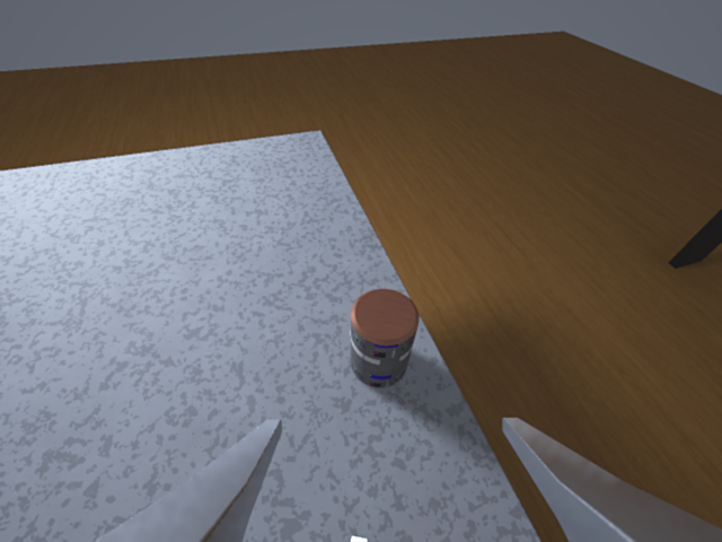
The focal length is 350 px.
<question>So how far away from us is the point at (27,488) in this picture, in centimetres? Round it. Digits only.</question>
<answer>35</answer>
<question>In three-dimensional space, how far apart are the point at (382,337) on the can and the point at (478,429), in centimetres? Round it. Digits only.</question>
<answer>17</answer>
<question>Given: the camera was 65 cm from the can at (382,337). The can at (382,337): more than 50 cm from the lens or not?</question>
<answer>Yes.</answer>
